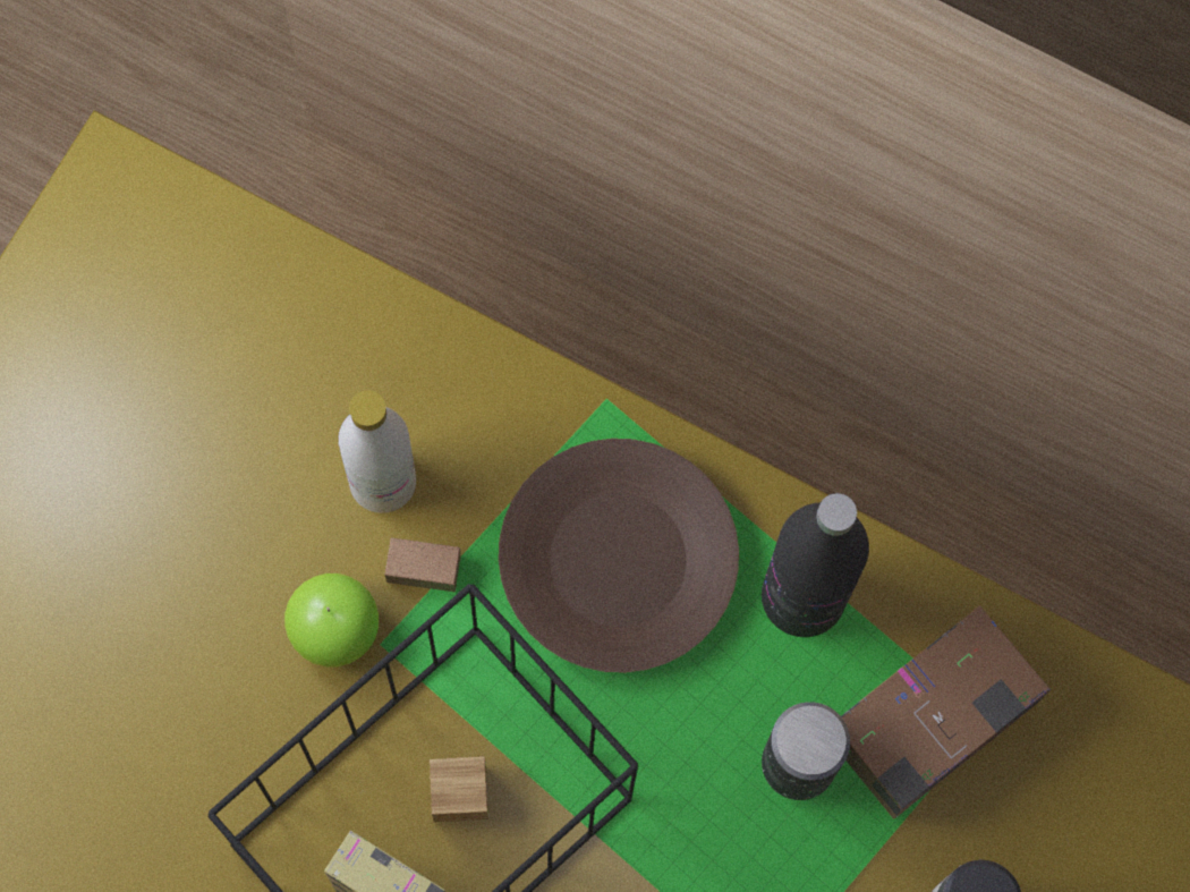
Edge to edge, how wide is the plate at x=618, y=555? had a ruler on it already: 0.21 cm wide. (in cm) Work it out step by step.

0.21 cm can't be right, so I'll go by the picture.
Distance from the camera ~ 251.1 cm
Opposite edges: (499, 555), (738, 555)
Size in the image = 738 - 499 = 239 px
Focal length ~ 2830 px
Actual size = distance from the camera * size in the image / focal length = 251.1 * 239 / 2830 = 21.2 cm
